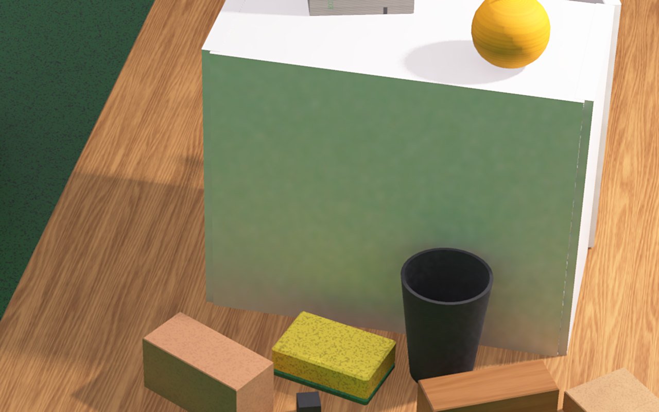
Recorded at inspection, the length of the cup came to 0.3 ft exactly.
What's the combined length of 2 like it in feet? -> 0.6 ft
